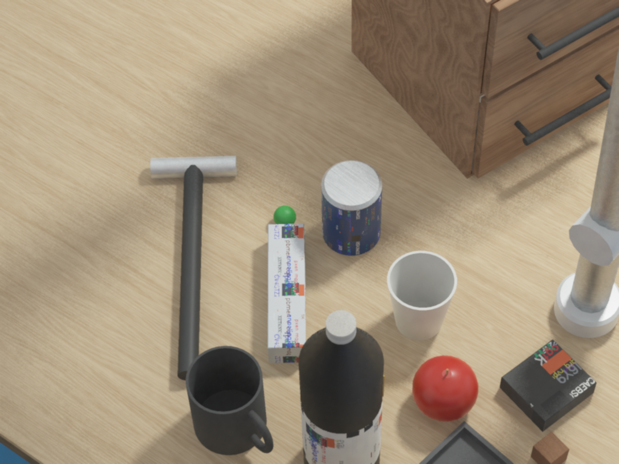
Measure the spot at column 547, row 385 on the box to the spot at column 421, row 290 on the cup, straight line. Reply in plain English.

Approximately 0.19 m.

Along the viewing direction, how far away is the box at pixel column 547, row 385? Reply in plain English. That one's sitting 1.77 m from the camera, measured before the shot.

The depth is 1.77 m.

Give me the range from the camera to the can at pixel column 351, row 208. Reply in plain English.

1.82 m from the camera.

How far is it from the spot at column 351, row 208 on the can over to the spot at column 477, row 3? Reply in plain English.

I get 0.29 m.

